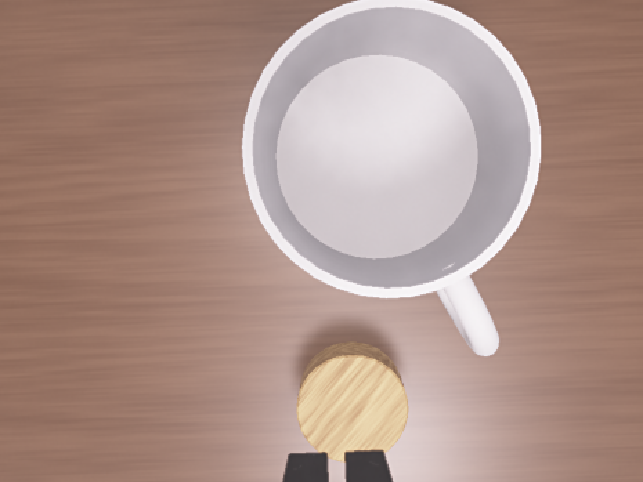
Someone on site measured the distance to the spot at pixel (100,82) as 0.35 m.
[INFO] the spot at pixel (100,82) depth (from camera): 0.35 m
